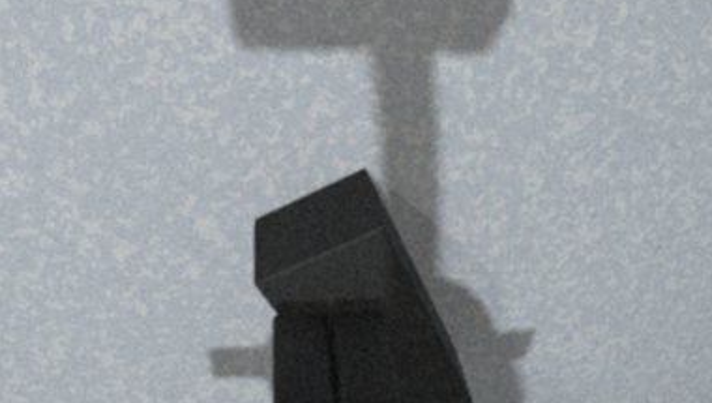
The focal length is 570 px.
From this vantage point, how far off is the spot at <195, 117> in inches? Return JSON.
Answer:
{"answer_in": 5.7}
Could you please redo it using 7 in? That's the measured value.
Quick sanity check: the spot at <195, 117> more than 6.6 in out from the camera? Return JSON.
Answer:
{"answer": true}
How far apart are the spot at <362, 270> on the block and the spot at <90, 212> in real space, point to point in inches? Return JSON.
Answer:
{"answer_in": 3.9}
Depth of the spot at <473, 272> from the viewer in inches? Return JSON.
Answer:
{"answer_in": 9.1}
